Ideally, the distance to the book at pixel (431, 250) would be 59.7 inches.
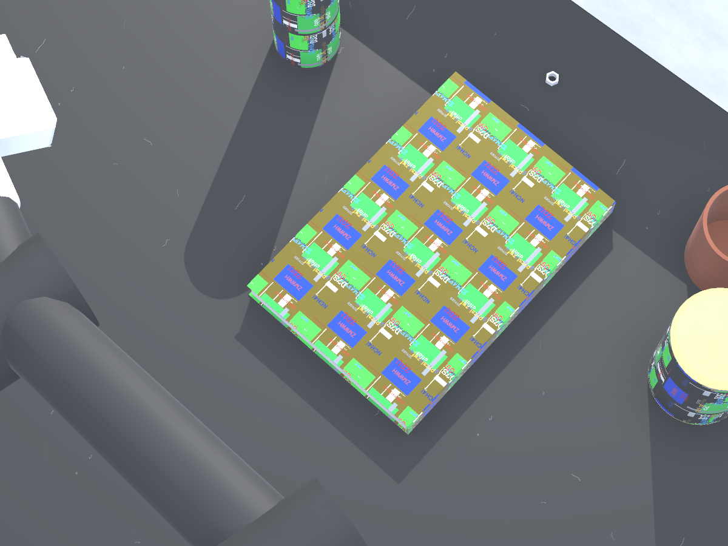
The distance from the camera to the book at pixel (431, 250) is 51.9 inches.
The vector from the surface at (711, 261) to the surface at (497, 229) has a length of 6.4 inches.
